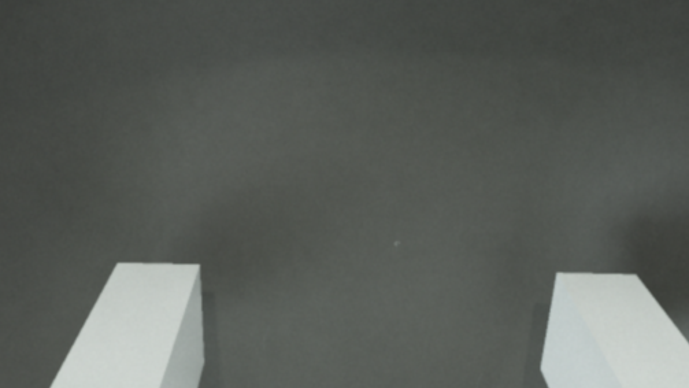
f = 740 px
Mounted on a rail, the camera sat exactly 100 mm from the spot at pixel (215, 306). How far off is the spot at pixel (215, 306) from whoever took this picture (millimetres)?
100
